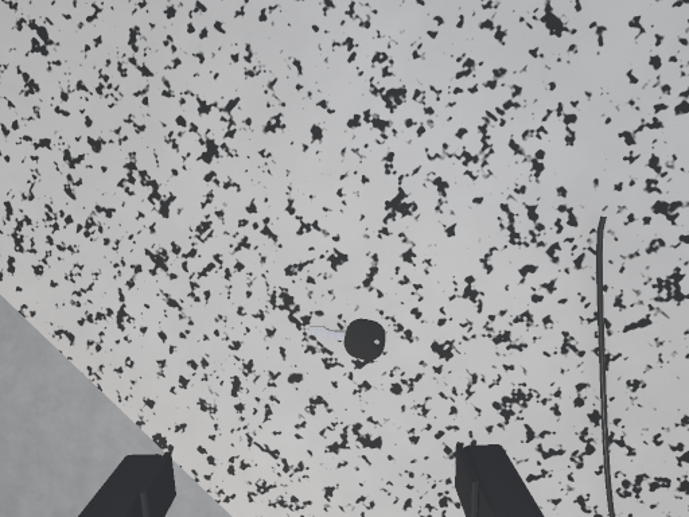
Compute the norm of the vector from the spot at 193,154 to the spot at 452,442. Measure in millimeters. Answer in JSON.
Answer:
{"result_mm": 264}
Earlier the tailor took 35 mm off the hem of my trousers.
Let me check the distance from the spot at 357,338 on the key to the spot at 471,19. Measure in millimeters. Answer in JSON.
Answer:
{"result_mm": 211}
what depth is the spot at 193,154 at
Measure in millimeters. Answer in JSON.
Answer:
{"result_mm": 282}
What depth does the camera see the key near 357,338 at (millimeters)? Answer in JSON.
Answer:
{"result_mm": 280}
